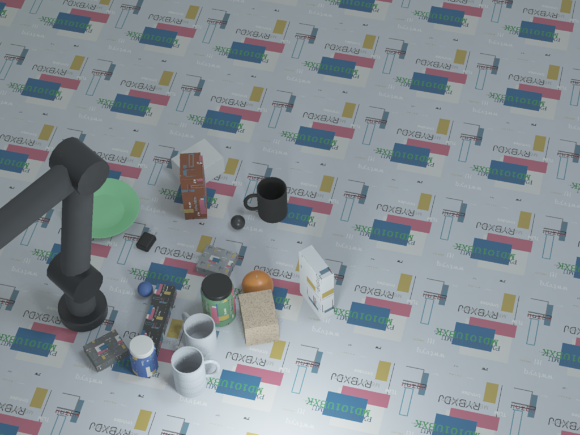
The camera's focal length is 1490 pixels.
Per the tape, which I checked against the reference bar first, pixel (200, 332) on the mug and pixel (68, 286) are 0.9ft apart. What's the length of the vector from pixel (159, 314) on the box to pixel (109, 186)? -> 1.1ft
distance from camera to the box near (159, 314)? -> 9.4ft
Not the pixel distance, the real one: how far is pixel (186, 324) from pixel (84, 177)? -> 1.3ft
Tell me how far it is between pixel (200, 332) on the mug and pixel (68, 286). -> 0.9ft
